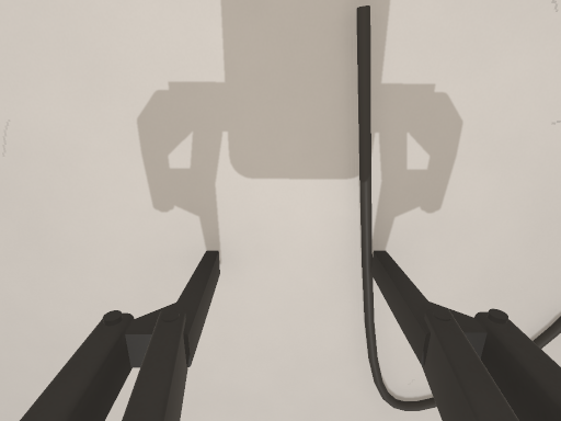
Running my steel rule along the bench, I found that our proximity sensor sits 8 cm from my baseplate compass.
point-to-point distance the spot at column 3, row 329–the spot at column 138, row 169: 10 cm
